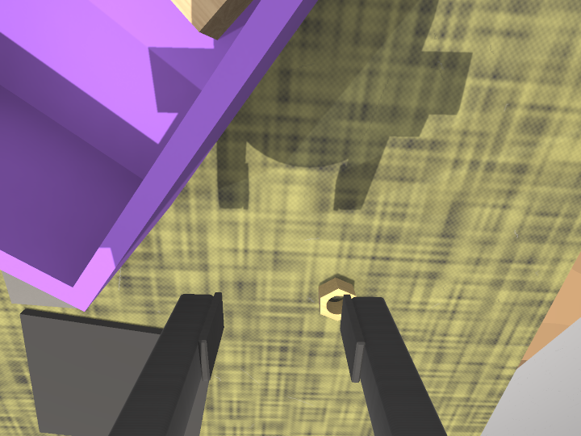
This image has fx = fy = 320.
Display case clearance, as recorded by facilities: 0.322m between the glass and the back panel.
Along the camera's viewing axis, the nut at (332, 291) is 0.168m out.
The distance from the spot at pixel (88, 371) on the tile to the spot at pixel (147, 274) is 0.084m.
